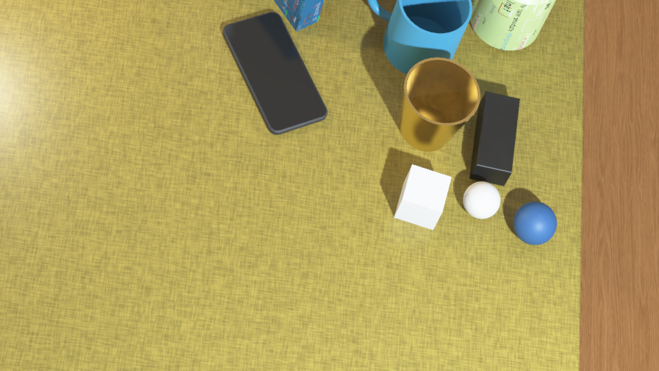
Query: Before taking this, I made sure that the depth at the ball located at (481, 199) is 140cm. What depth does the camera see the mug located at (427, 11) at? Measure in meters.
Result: 1.5 meters
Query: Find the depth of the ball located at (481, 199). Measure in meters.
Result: 1.4 meters
